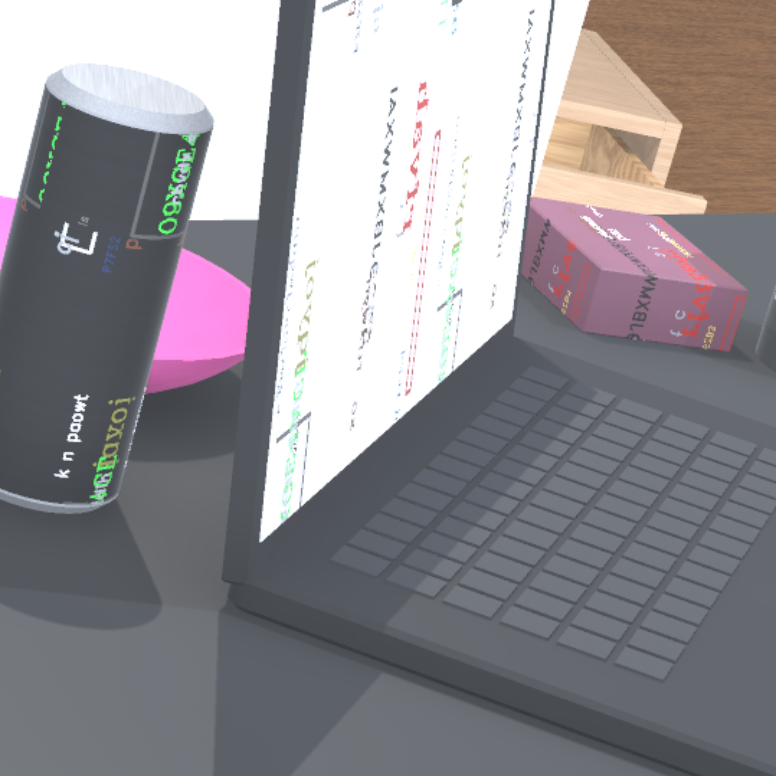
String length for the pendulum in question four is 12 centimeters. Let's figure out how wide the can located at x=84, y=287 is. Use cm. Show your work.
Depth ≈ 108.4 cm
Edge pixels: (0, 269), (165, 310)
Span in the image = √((165 - 0)² + (310 - 269)²) = 170 px
Focal length ≈ 3500 px
Physical span = depth · span in the image / focal length = 108.4 · 170 / 3500 = 5.3 cm
